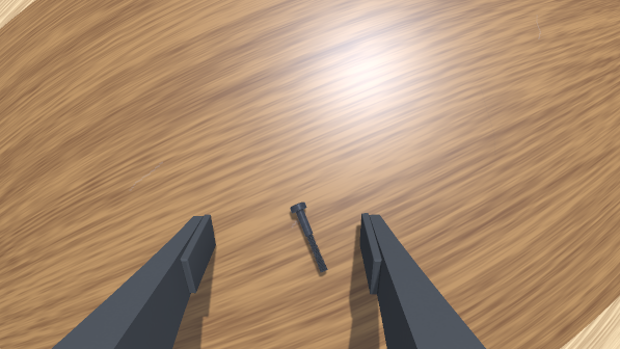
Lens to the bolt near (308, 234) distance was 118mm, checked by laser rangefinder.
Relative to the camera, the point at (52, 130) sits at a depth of 134mm.
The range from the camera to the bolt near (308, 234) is 118mm.
